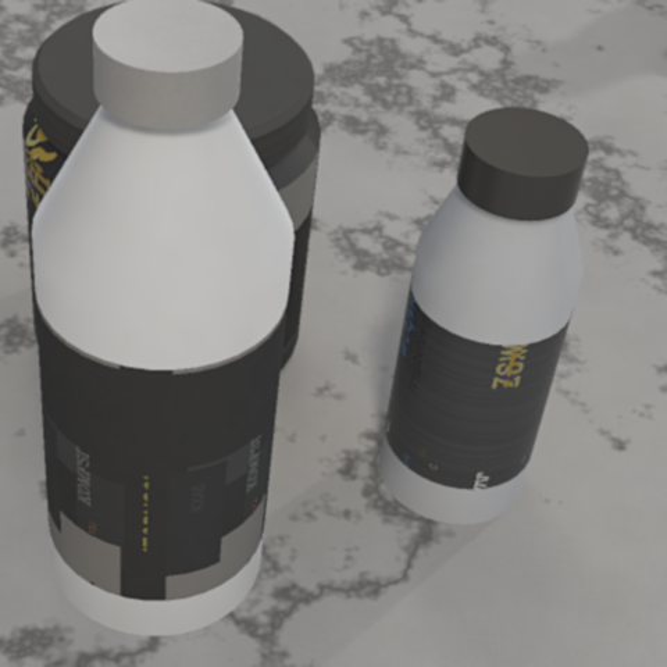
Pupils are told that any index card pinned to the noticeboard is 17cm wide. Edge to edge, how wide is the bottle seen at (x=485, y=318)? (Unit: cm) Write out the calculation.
Distance from the camera ≈ 35.8 cm
Opposite edges: (409, 293), (564, 336)
Apparent size = √((564 − 409)² + (336 − 293)²) = 161 px
Focal length ≈ 1370 px
Physical size = distance from the camera × apparent size ÷ focal length = 35.8 × 161 ÷ 1370 = 4.2 cm
